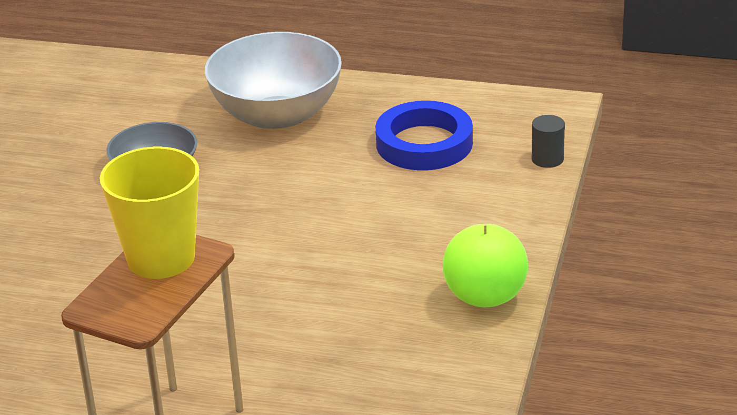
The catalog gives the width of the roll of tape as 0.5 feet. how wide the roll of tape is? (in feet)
Based on your figure, 0.5 feet.

